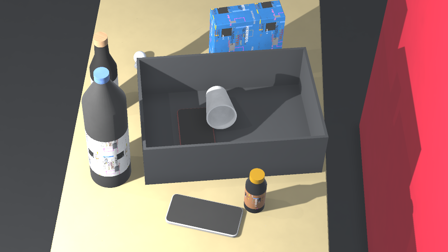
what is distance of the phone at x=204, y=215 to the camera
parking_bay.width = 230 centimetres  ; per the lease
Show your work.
True size ≈ 15.0 cm
Endpoints: (169, 207), (240, 223)
Size in the image = √((240 - 169)² + (223 - 207)²) = 73 px
Focal length ≈ 910 px
Distance = focal length · true size / size in the image = 910 · 15.0 / 73 = 187.0 cm
